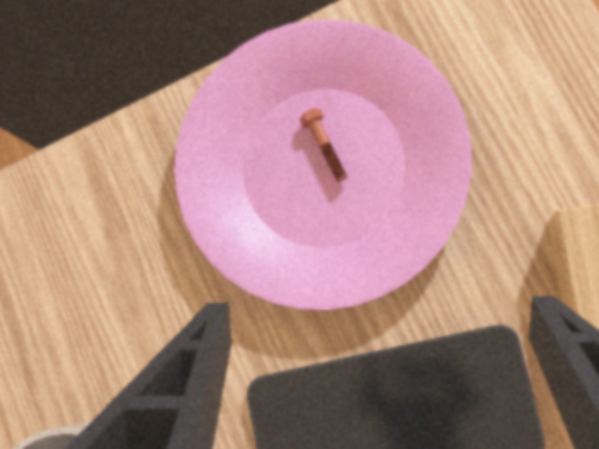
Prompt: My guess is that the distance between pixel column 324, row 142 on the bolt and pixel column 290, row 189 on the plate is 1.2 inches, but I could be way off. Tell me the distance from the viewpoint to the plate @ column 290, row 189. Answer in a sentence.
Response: The depth is 18.7 inches.

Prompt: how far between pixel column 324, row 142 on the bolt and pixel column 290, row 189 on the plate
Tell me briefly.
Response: approx 1.4 inches

